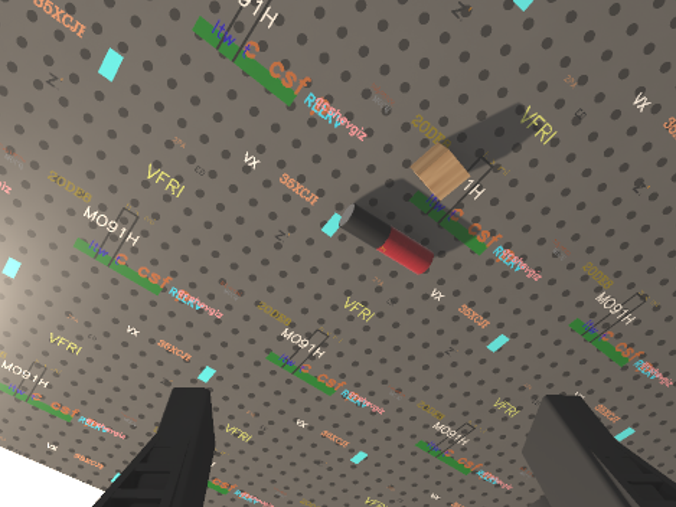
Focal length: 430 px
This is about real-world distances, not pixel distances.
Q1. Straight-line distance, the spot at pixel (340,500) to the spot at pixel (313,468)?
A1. About 5.5 centimeters

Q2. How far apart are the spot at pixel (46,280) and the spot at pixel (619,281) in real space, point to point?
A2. About 41.4 centimeters

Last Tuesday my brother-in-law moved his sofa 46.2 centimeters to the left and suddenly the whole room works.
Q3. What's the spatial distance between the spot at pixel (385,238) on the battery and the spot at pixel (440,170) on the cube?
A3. About 5.2 centimeters

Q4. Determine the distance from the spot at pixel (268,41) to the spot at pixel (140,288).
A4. About 18.9 centimeters

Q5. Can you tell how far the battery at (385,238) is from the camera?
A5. About 27.9 centimeters

